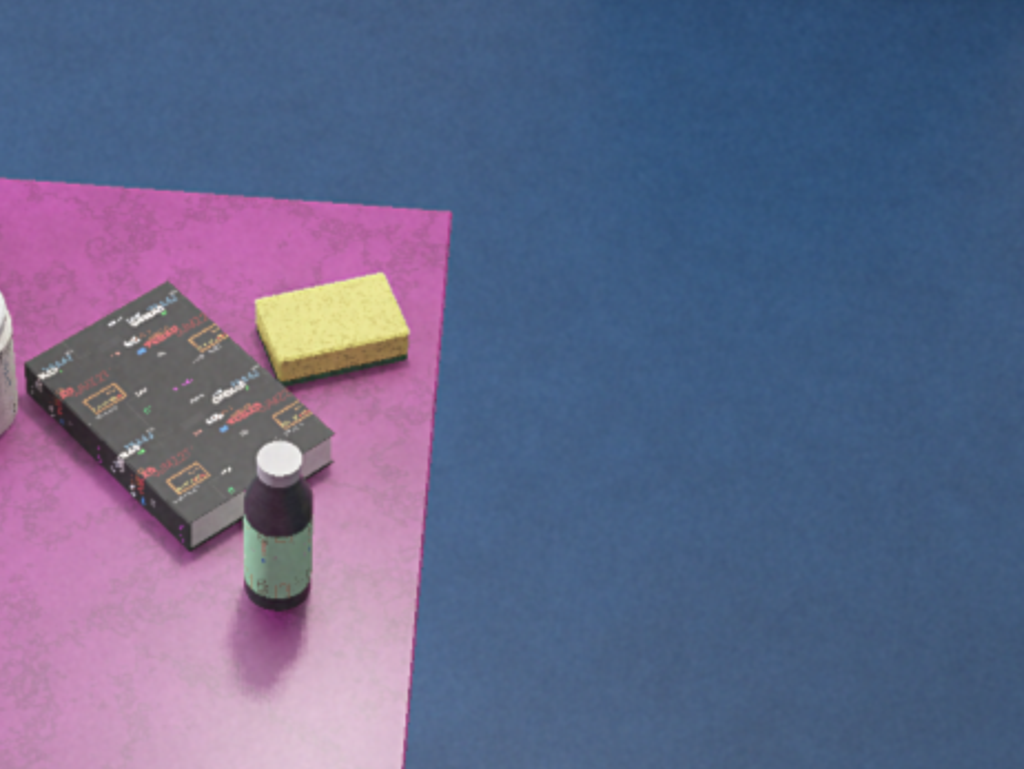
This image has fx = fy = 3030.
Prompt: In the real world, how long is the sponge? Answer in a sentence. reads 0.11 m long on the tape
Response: That's given as 0.11 m.

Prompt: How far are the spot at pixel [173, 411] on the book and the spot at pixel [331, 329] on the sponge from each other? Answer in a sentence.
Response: It comes to 0.15 m.

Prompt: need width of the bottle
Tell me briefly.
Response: 0.05 m

